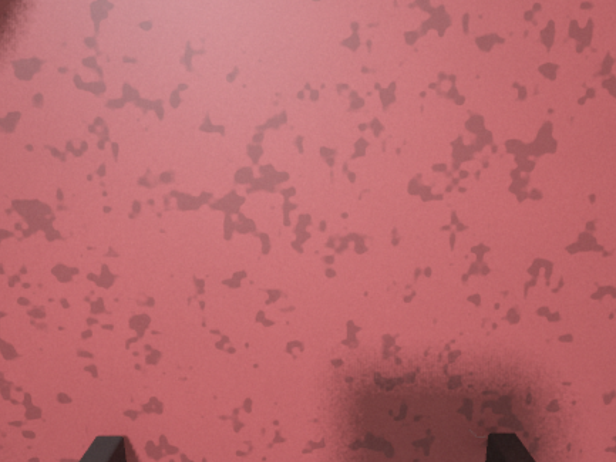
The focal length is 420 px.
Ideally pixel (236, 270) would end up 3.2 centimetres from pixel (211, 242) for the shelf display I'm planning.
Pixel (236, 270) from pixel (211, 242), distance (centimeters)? 0.9 centimetres
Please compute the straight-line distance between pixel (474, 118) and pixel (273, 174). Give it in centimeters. 4.9 centimetres
